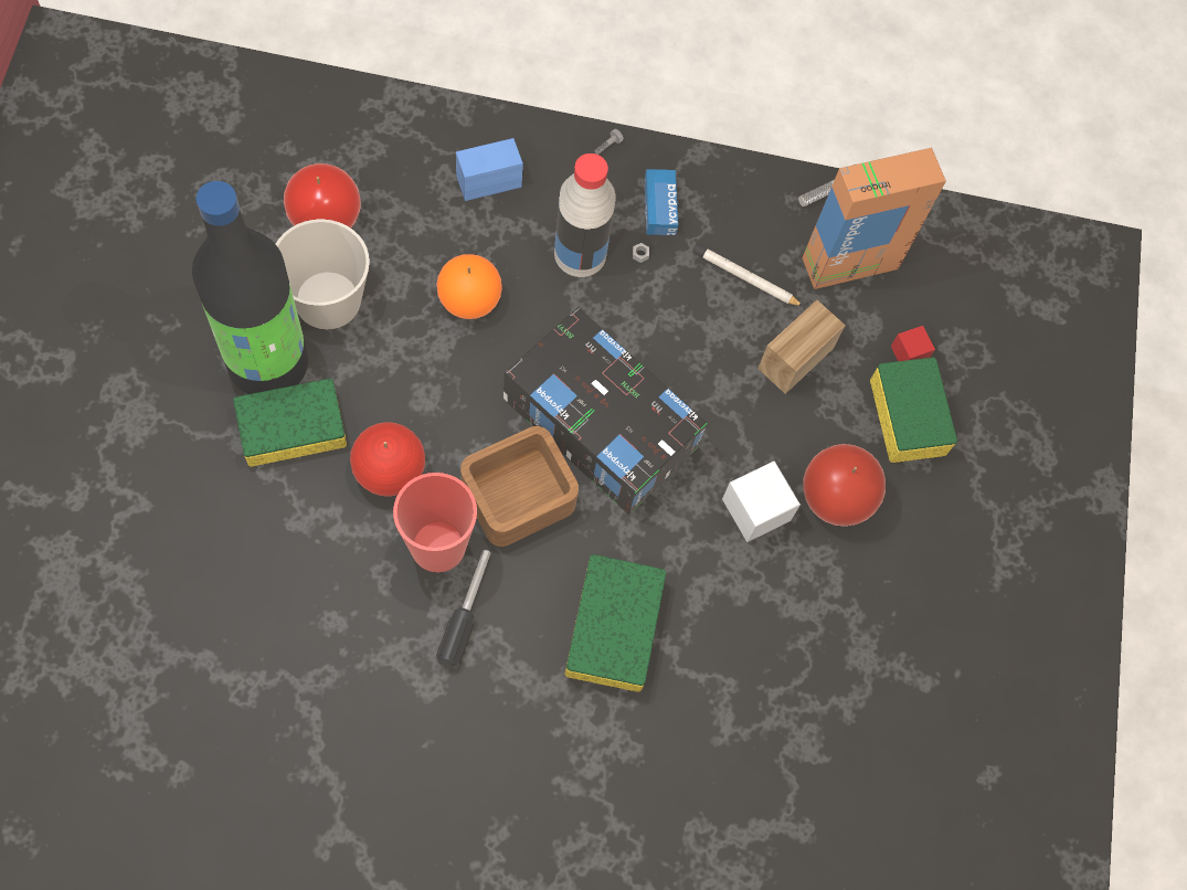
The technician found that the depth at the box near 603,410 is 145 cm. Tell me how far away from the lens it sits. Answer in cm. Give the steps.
Depth ≈ 145.0 cm (as stated)
No estimate is needed, so the answer is 145.0 cm.
